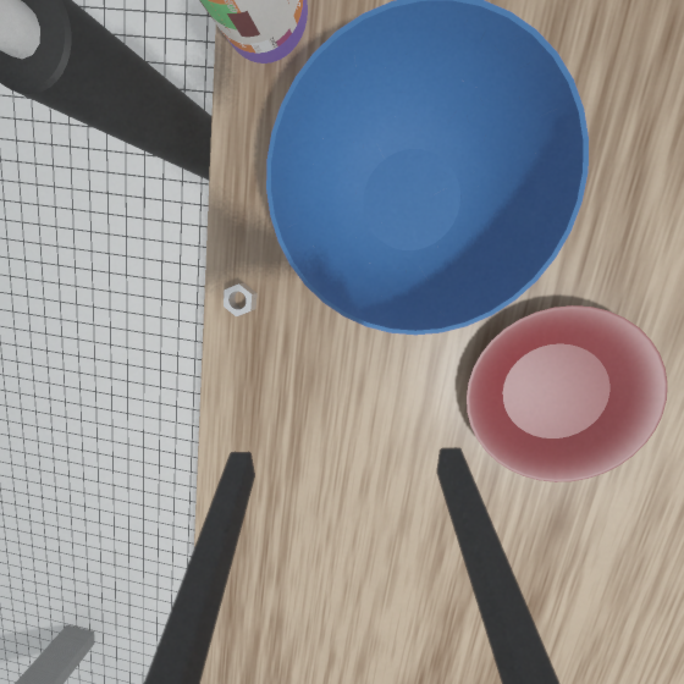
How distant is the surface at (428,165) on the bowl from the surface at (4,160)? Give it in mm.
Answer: 1262 mm
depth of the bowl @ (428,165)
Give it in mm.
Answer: 287 mm
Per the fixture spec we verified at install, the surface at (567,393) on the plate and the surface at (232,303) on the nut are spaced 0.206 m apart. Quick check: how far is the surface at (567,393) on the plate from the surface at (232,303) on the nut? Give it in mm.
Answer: 206 mm
